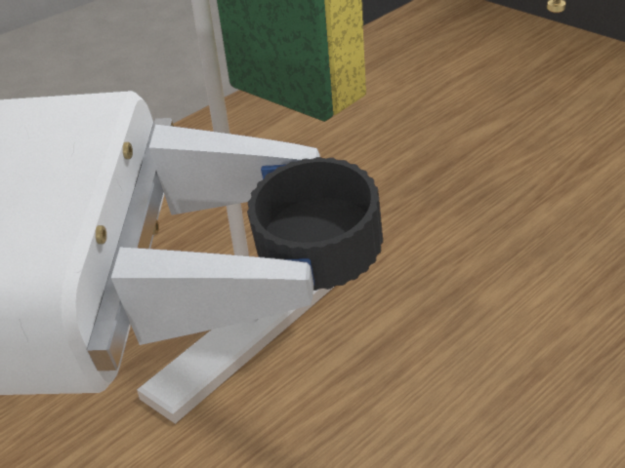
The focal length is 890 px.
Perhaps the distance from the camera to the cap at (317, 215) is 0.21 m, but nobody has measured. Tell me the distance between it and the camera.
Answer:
0.259 m.
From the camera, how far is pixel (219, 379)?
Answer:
0.51 m.
